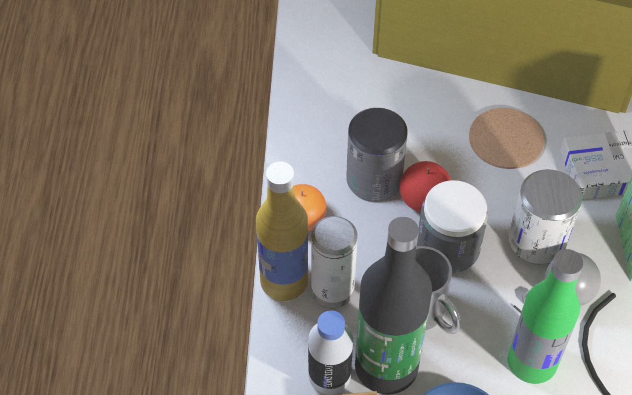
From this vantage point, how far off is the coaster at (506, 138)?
I'd say 1555 mm.
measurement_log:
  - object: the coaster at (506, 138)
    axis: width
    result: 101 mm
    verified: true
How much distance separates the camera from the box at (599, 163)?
It's 1503 mm away.
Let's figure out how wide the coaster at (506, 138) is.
101 mm
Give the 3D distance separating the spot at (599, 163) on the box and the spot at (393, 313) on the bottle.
Straight line: 456 mm.
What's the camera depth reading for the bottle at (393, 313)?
The camera is 1193 mm from the bottle at (393, 313).
